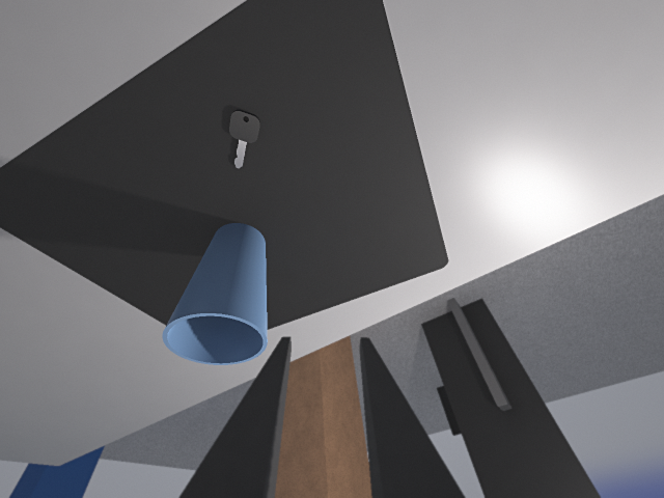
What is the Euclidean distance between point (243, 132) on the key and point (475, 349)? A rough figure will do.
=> 67 in
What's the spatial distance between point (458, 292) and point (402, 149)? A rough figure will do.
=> 68 in
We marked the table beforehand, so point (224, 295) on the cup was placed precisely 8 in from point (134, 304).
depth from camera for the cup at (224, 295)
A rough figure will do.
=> 7 in
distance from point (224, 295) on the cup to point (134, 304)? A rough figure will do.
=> 8 in
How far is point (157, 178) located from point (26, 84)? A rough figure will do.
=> 3 in
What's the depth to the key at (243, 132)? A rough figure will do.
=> 8 in
